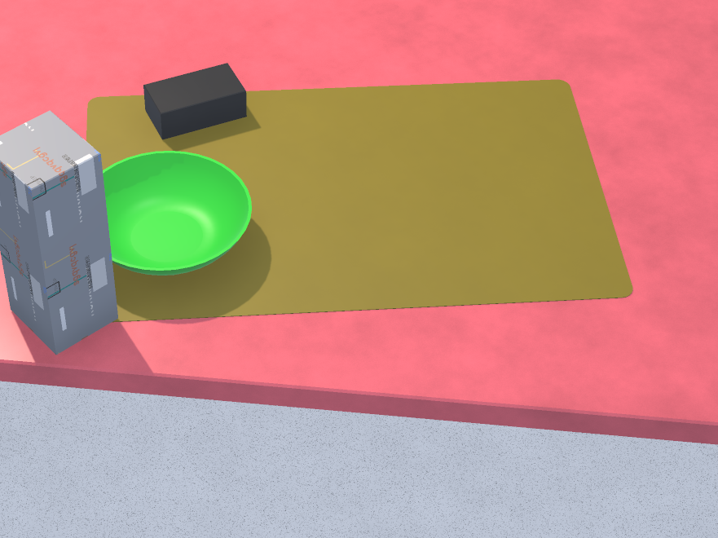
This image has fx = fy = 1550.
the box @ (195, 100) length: 0.1 m.
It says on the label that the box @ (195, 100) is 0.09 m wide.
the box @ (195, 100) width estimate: 0.09 m.
